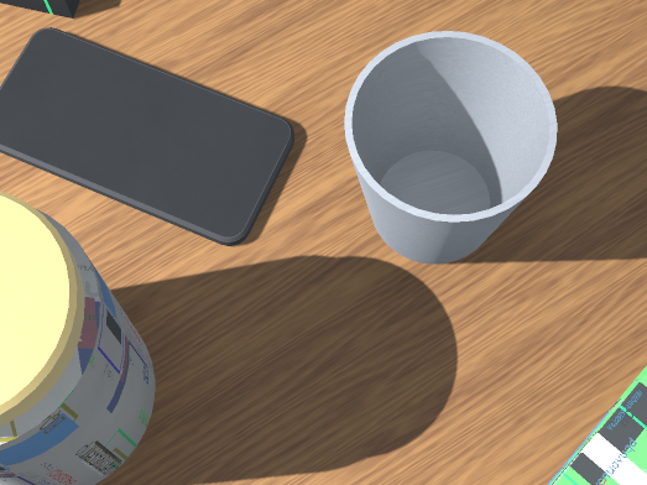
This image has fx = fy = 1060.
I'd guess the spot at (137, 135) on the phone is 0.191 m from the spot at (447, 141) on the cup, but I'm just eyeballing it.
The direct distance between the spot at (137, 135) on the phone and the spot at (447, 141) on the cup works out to 0.147 m.
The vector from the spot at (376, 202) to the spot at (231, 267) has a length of 0.095 m.
